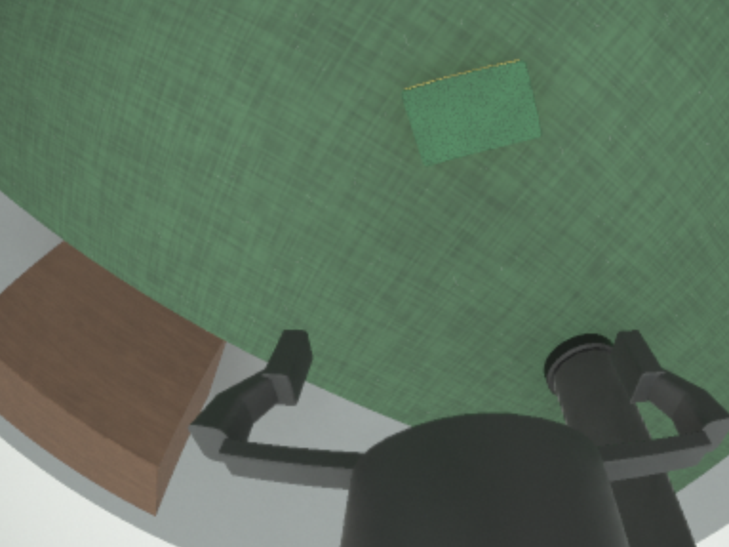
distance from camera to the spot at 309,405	156.8 cm
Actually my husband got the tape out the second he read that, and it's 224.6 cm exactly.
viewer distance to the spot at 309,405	224.6 cm
